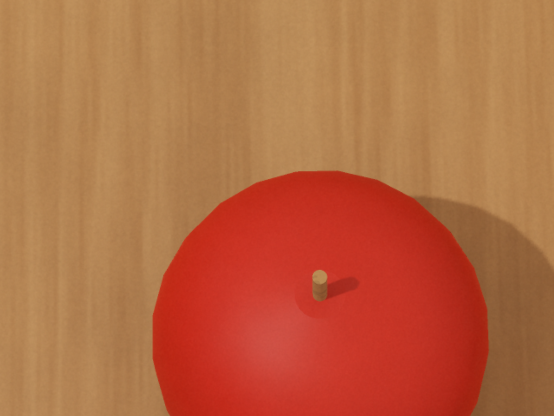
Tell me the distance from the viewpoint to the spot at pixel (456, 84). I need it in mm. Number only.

568

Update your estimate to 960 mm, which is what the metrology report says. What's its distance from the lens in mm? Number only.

960

